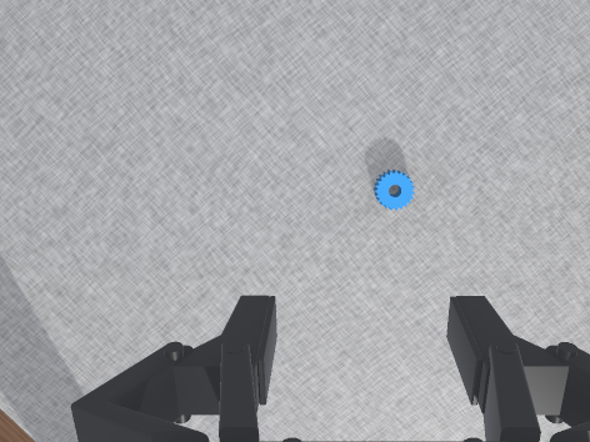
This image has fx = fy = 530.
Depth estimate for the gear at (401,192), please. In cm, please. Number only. 44.2
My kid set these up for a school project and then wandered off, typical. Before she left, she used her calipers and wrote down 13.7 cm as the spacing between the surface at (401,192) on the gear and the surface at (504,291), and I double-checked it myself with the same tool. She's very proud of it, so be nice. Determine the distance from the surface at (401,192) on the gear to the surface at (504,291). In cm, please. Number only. 13.7
